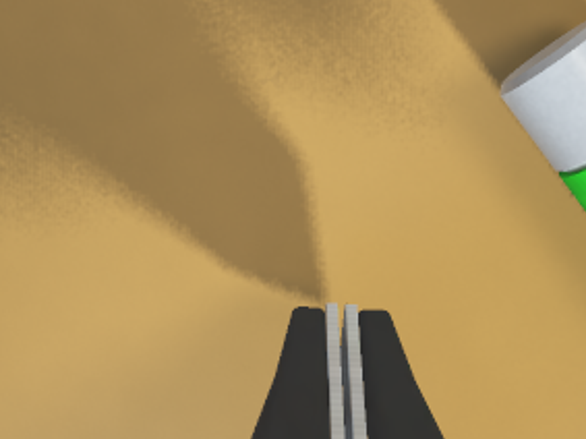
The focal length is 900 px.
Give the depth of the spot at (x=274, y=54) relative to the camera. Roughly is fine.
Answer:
Approximately 13 centimetres
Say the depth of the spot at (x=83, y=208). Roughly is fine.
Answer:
Approximately 14 centimetres
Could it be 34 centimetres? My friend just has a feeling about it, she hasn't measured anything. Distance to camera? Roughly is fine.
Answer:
Approximately 14 centimetres
